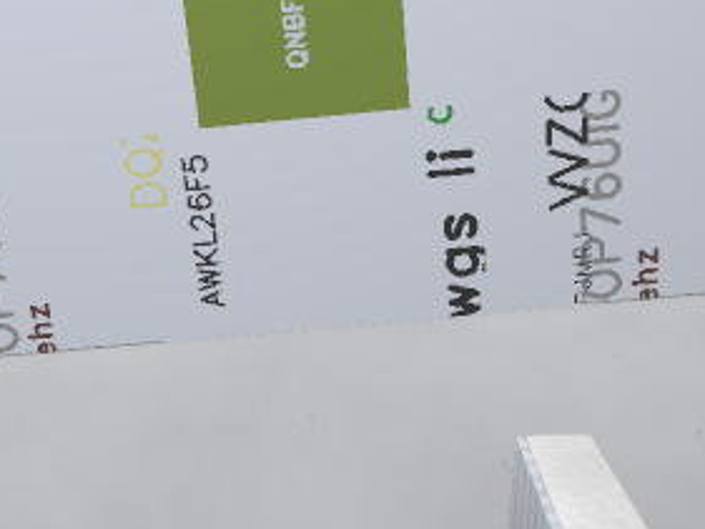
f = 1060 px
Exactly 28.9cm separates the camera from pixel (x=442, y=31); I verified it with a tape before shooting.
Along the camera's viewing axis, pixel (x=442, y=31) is 28.9cm out.
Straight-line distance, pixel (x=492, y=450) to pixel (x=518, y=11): 13.4cm.
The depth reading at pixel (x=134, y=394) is 32.3cm.
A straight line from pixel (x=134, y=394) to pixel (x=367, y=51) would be 12.5cm long.
